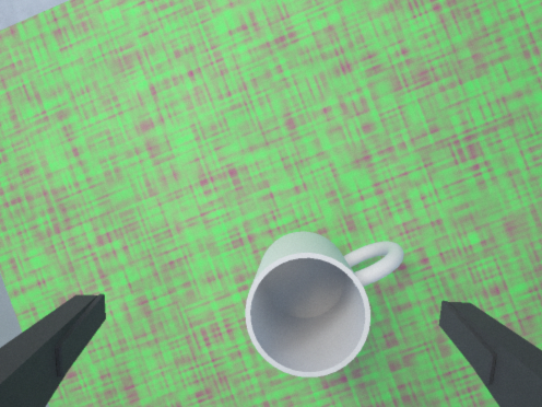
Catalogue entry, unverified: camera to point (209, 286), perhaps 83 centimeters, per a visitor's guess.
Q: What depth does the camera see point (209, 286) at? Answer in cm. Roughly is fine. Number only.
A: 34
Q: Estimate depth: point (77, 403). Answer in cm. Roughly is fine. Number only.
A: 35
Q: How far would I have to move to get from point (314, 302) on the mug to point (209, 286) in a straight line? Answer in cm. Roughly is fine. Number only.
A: 9
